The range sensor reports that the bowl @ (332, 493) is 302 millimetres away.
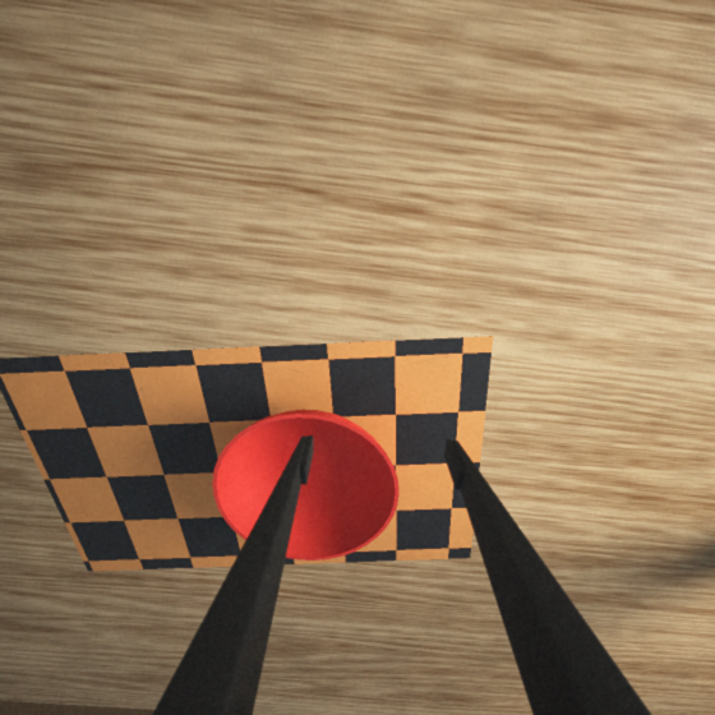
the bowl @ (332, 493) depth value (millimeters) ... 302
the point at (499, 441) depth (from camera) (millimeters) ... 290
